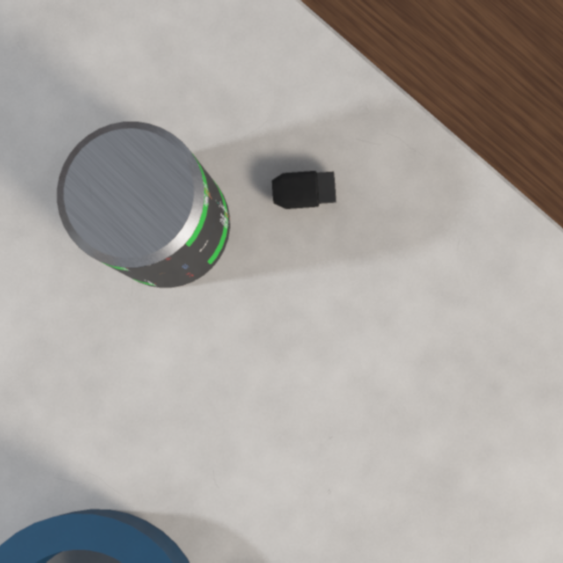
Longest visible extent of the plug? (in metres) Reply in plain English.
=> The span of the plug along its longest direction is 0.032 m.
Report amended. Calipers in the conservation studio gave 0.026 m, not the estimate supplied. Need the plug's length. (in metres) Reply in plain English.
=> The true length of the plug, not its pixel size, is 0.026 m.
